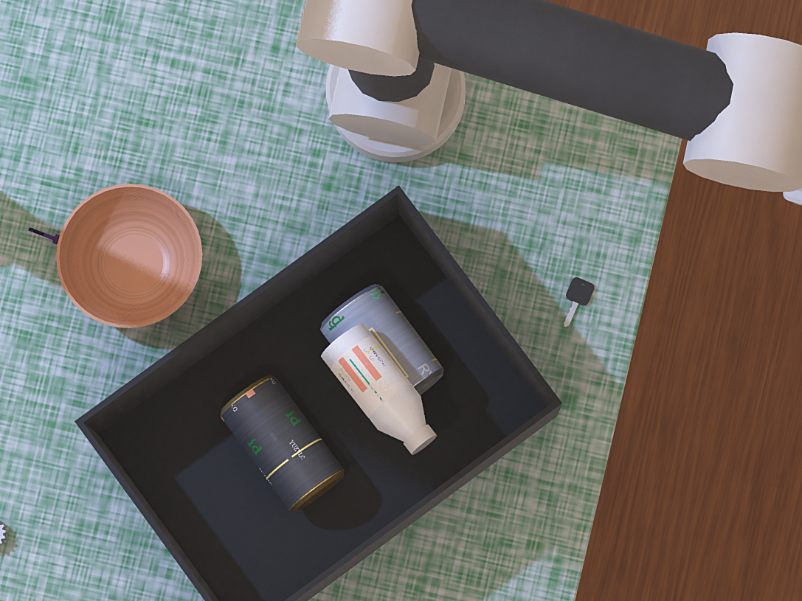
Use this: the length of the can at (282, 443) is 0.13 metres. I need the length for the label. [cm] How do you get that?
Actual size = 13.0 cm, as given
No estimate is needed, so the answer is 13.0 cm.
